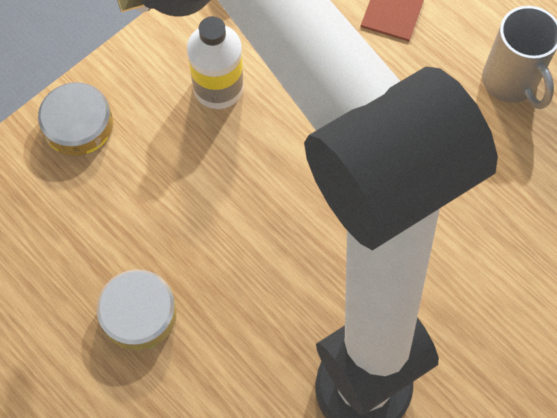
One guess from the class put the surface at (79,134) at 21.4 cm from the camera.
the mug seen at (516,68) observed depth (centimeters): 111.3
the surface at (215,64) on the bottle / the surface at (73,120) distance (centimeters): 18.6
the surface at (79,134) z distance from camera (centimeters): 112.7
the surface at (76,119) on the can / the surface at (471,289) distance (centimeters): 50
